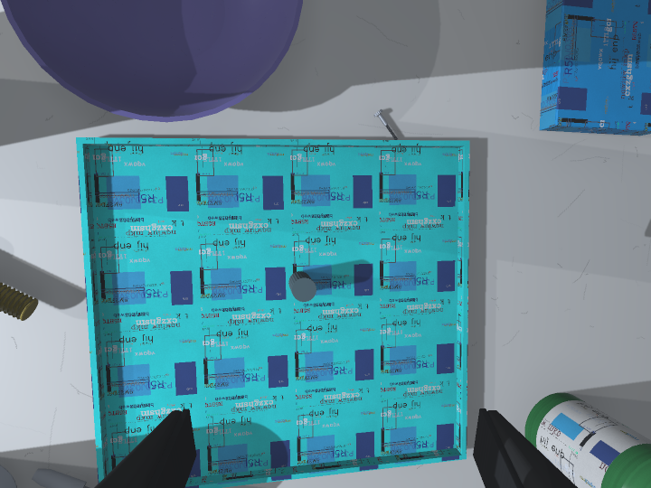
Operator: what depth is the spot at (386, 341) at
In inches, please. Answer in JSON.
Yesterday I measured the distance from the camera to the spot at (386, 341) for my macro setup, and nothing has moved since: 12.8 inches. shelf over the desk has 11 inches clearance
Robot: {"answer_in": 12.8}
